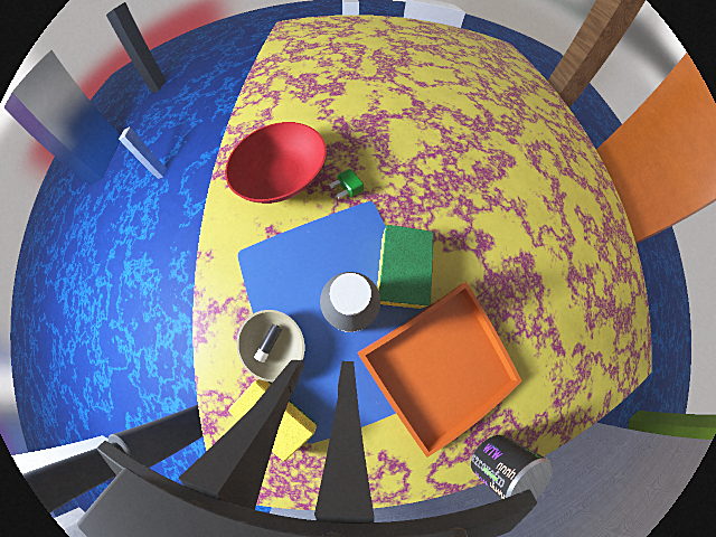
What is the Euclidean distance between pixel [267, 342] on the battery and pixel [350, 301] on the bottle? 162 millimetres
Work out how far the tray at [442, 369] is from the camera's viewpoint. 292 millimetres
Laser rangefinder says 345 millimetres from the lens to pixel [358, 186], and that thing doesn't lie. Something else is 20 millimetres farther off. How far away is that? 365 millimetres
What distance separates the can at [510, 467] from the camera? 183 millimetres
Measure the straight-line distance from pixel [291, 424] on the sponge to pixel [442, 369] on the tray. 204 millimetres
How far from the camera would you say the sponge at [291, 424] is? 241 millimetres
